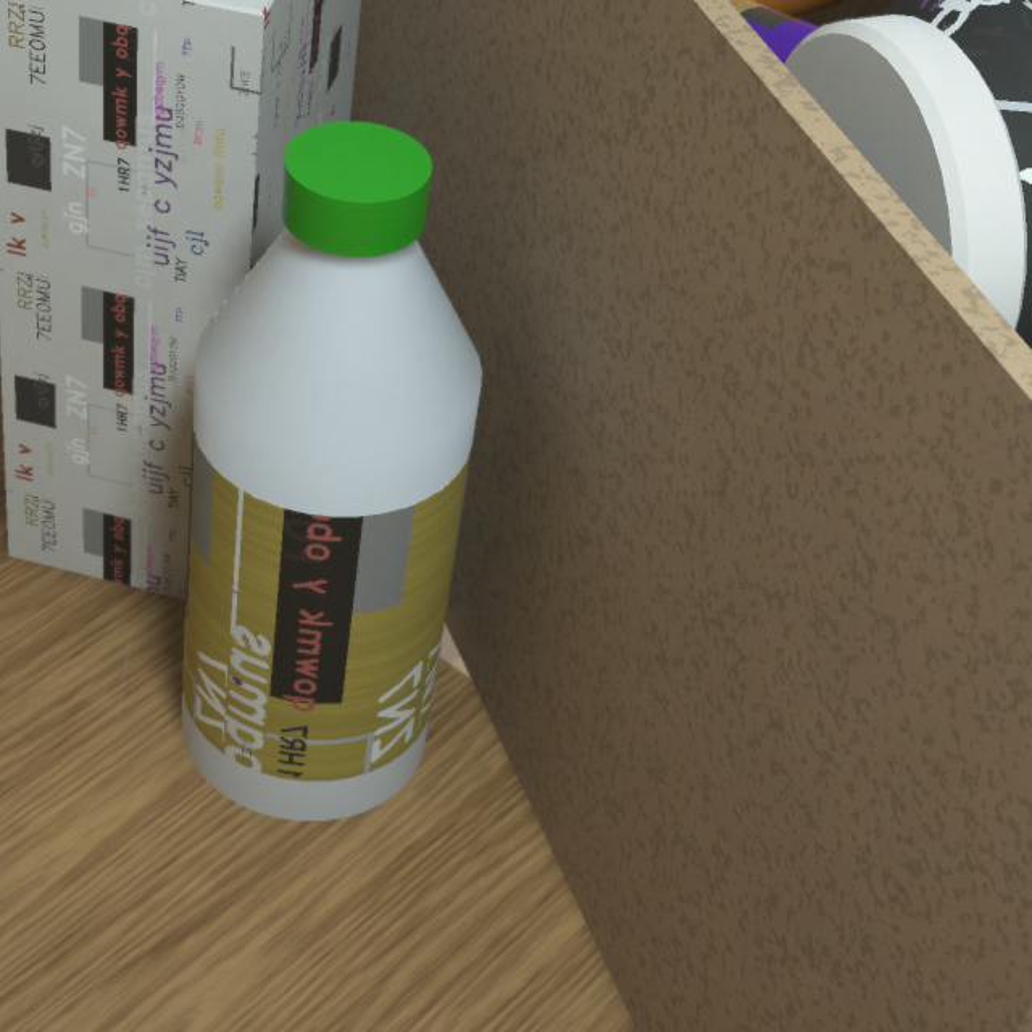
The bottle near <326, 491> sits 17.4 inches from the camera.
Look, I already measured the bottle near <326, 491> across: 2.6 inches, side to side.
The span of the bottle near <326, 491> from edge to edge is 2.6 inches.
